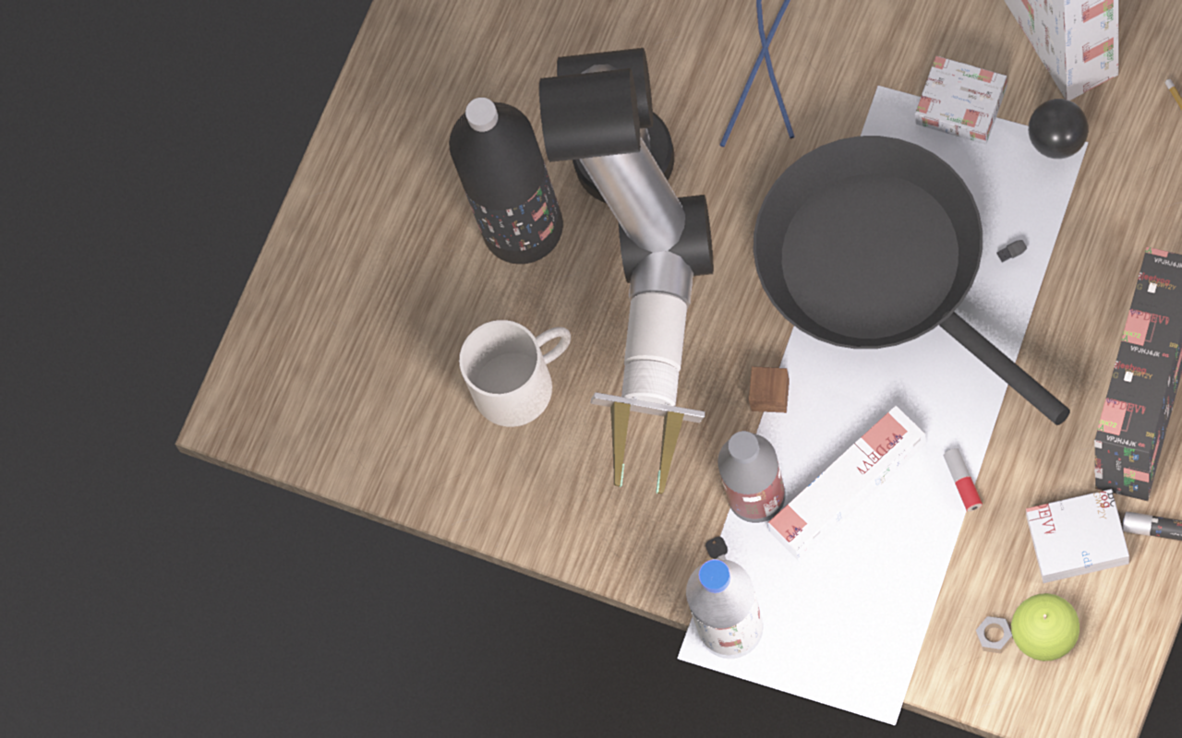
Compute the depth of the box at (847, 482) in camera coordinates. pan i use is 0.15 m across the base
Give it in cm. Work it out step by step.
Real size ≈ 18.5 cm
Edges: (781, 543), (912, 422)
Size in pixels = √((912 − 781)² + (543 − 422)²) = 178 px
Focal length ≈ 4150 px
Distance from the camera = focal length × real size ÷ size in pixels = 4150 × 18.5 ÷ 178 = 431.3 cm
